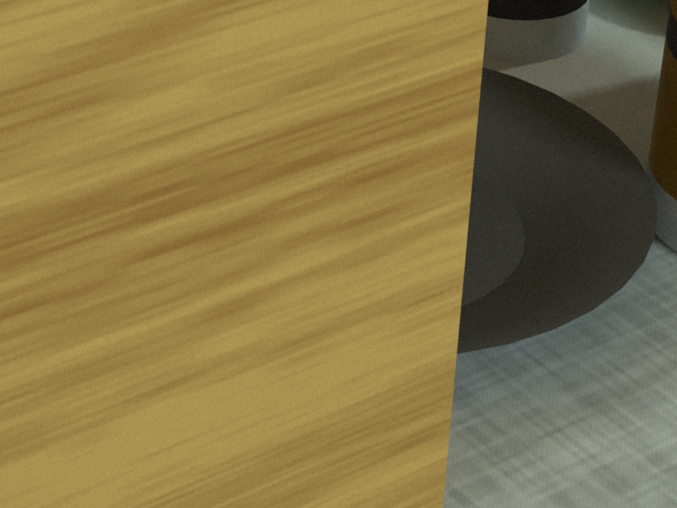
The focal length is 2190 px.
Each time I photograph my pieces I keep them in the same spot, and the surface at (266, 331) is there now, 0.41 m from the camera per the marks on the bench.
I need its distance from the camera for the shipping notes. 0.41 m
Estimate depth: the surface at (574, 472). about 0.596 m
